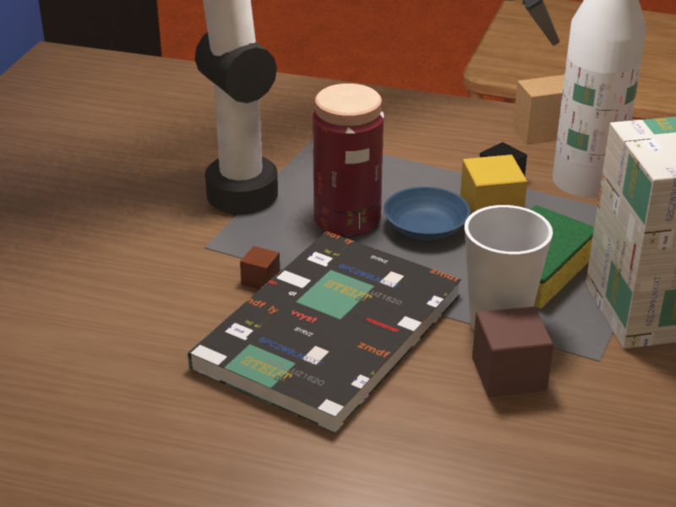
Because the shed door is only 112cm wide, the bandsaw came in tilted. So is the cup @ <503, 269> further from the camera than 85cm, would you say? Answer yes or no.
yes
